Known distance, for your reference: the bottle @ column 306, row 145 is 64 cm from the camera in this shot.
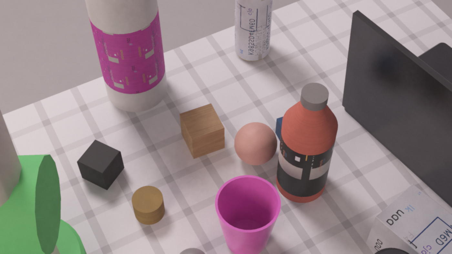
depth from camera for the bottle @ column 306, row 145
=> 64 cm
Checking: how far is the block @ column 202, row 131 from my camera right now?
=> 73.9 cm
